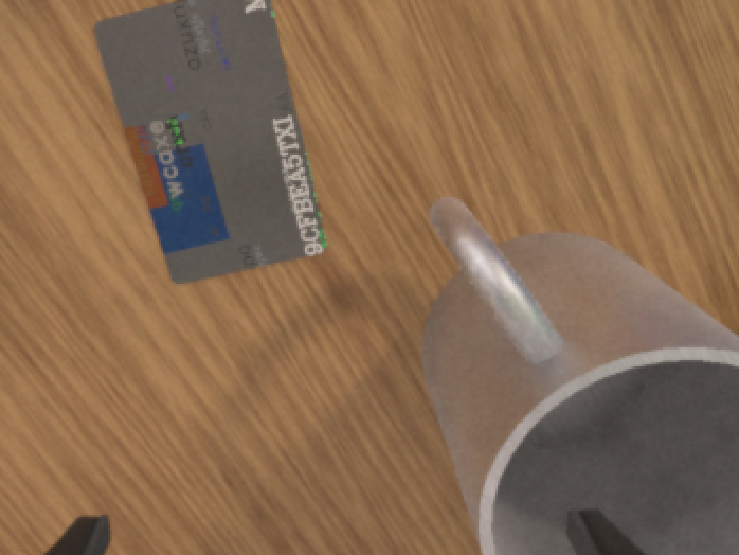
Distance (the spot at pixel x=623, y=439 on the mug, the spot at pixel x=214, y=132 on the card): 17.2cm
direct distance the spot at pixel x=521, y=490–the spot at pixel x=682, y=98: 13.4cm
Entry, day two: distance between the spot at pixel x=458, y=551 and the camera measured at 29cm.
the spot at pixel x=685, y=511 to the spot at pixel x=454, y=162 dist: 12.5cm
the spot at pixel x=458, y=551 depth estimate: 29cm
